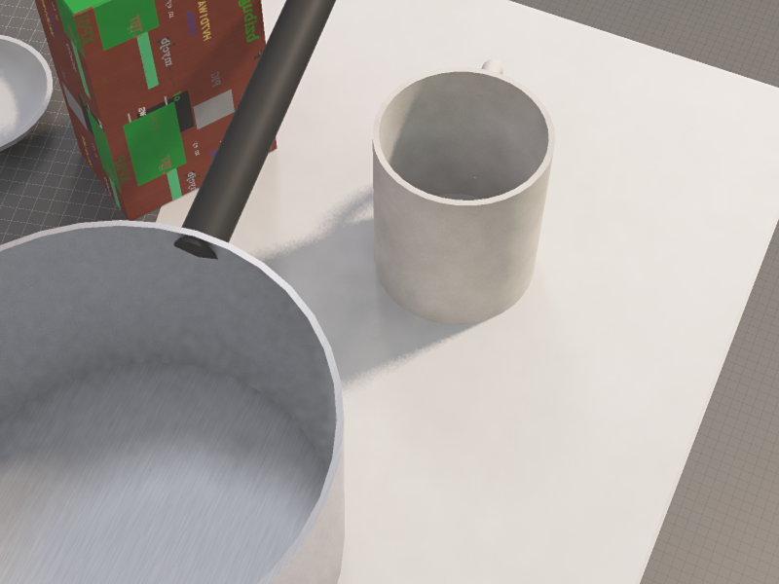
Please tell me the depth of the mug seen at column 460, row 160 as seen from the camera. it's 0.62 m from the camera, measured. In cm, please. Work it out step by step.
Depth ≈ 62.0 cm (your figure)
Answer: 62.0 cm
